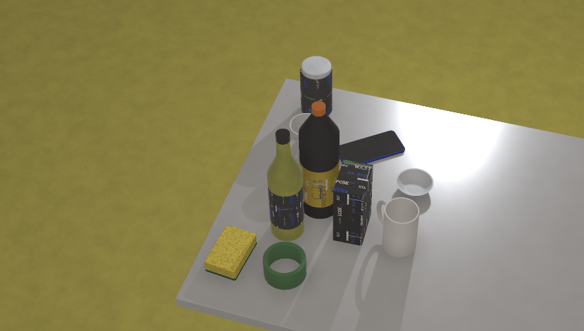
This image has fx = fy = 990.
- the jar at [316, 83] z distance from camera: 2.37 m
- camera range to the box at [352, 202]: 2.09 m
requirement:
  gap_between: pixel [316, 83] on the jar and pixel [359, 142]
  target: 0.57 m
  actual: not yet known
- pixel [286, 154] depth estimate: 2.03 m
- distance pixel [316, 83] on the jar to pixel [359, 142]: 0.18 m
